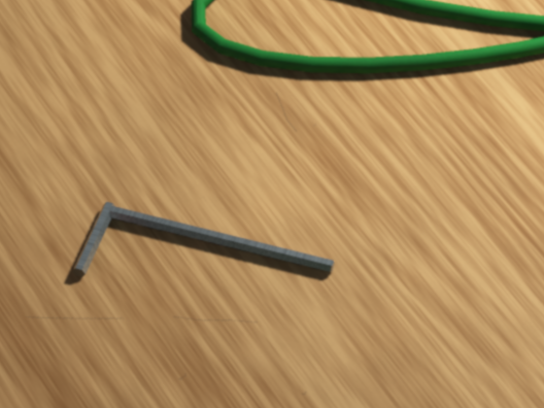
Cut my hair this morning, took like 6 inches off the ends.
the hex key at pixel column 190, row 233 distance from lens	31 inches
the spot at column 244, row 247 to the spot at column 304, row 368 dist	2 inches
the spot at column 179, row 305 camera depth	30 inches
